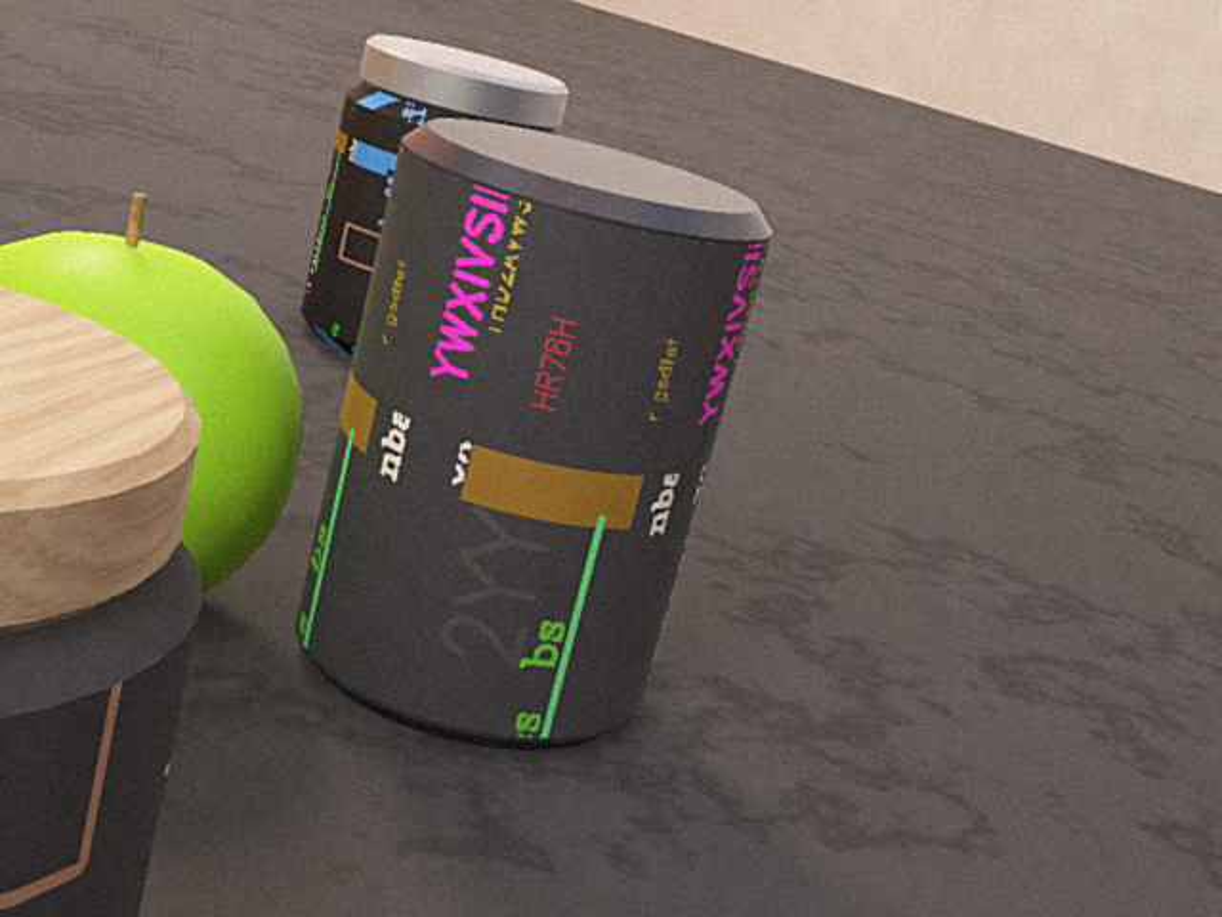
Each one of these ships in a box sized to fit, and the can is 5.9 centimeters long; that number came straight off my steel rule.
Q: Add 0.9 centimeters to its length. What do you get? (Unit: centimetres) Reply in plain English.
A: That would be 6.8 centimeters.
